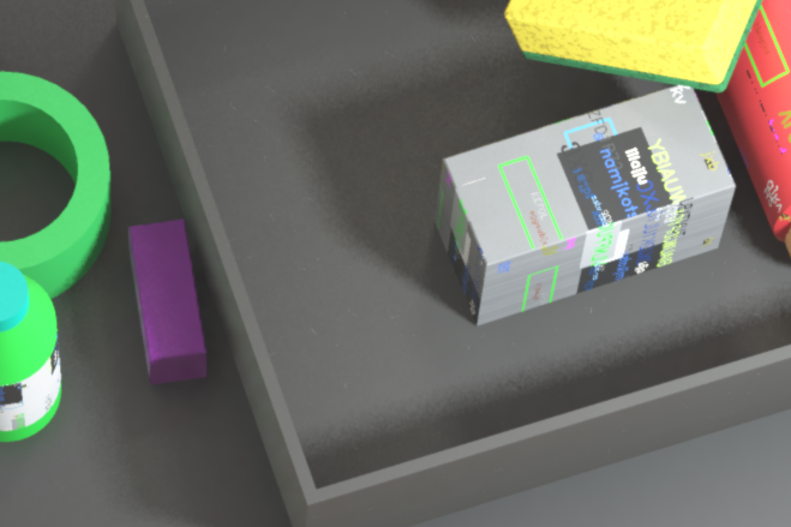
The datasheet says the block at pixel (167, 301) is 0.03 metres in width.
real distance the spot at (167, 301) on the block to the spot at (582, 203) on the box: 0.22 metres
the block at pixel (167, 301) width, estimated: 0.03 metres
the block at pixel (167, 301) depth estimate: 2.14 metres
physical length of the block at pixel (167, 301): 0.08 metres
